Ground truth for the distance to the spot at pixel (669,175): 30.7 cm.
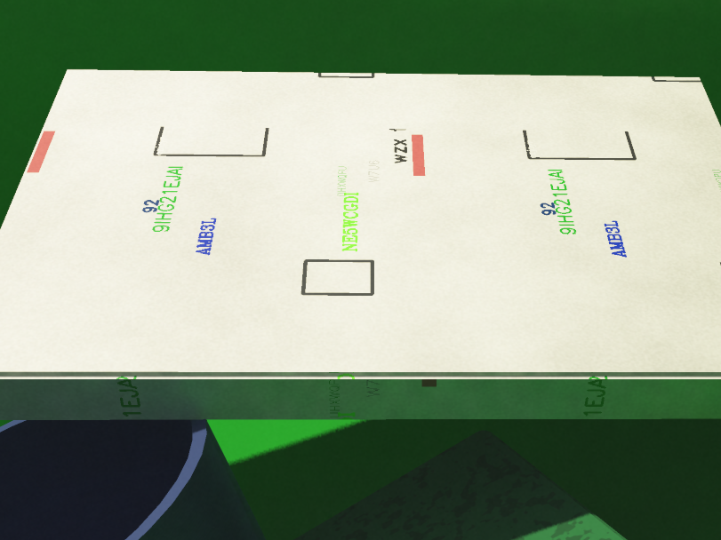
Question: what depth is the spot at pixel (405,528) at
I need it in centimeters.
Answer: 27.9

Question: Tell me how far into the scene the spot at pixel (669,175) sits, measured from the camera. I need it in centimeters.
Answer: 30.7

